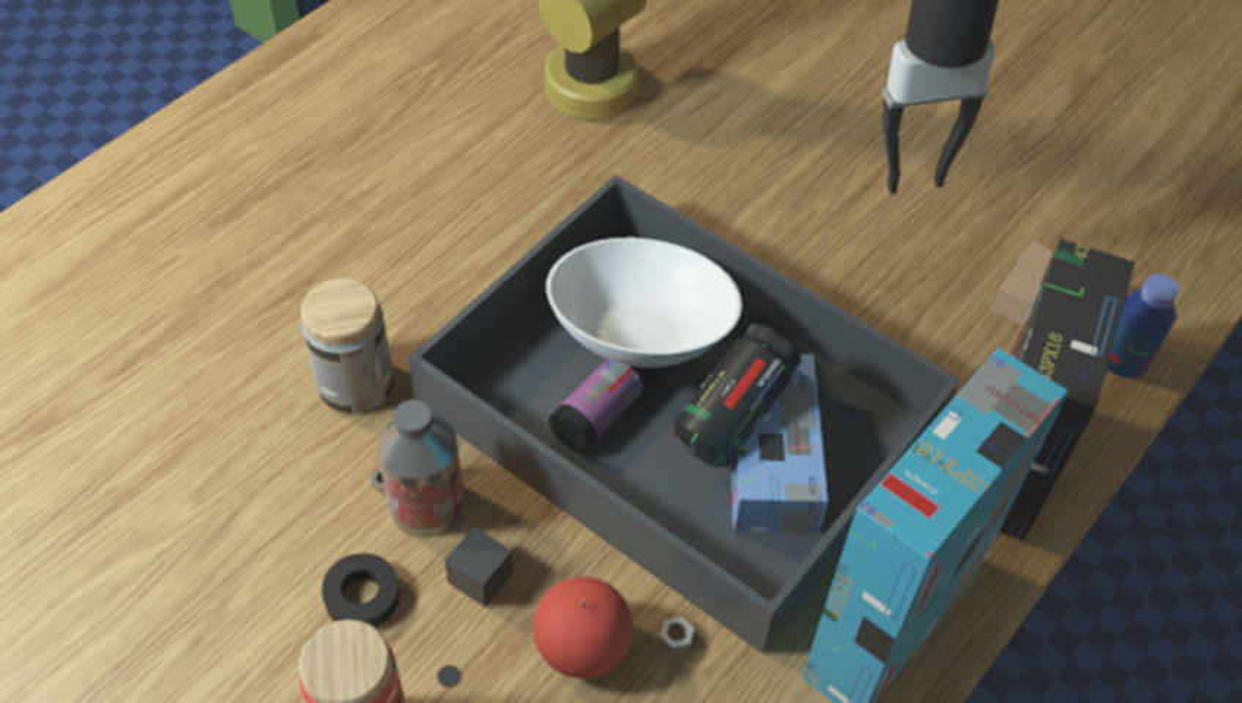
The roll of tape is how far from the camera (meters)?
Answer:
~1.171 metres.
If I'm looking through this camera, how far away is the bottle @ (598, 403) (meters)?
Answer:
~1.247 metres.
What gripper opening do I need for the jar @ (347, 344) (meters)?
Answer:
~0.071 metres.
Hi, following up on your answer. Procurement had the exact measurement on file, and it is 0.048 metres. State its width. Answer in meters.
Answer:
0.048 metres.
